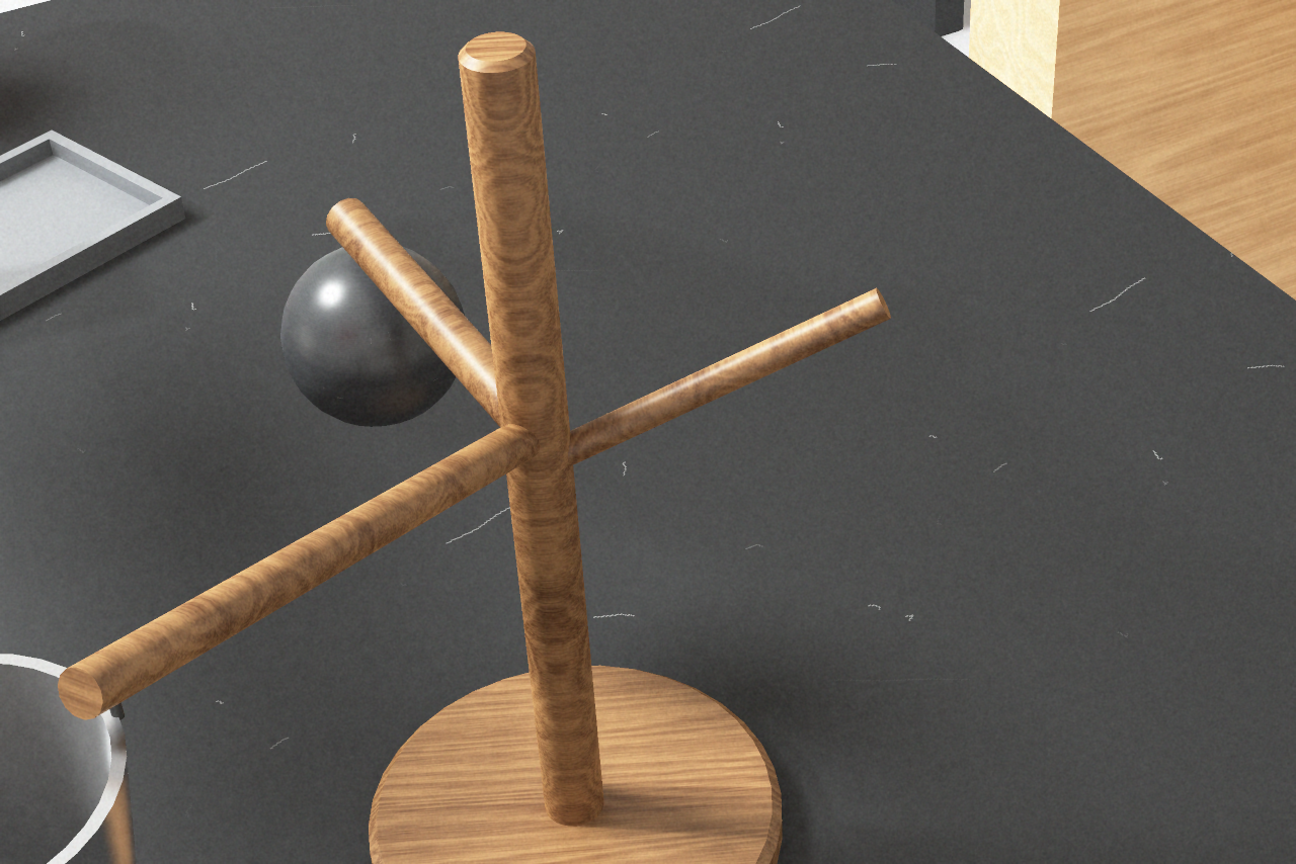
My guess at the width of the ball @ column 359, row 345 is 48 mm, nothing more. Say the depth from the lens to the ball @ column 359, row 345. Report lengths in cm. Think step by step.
Real size ≈ 5.3 cm
Edges: (293, 287), (408, 419)
Size in pixels = sqrt((408 - 293)^2 + (419 - 287)^2) = 175 px
Focal length ≈ 2240 px
Depth = focal length * real size / size in pixels = 2240 * 5.3 / 175 = 67.8 cm
